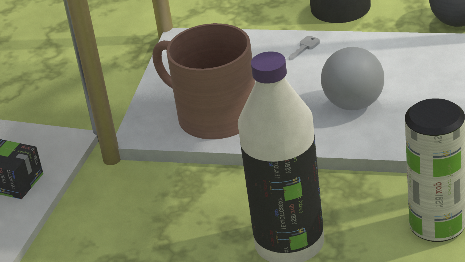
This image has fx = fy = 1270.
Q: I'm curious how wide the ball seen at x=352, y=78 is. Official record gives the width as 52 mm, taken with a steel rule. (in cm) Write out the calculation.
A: Real size = 5.2 cm (given)
There's nothing to calculate: the width is 5.2 cm.
